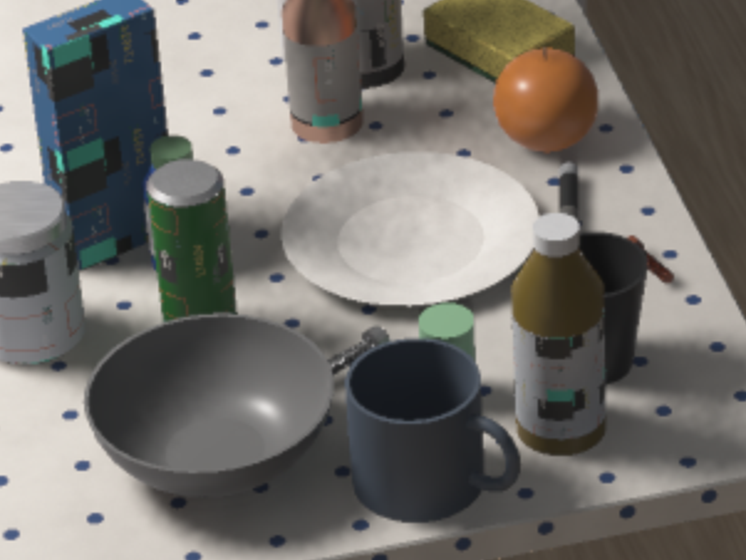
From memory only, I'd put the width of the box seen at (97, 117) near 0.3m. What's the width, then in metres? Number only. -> 0.1
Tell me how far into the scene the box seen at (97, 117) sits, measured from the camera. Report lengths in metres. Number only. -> 2.3
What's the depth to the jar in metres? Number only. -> 2.2
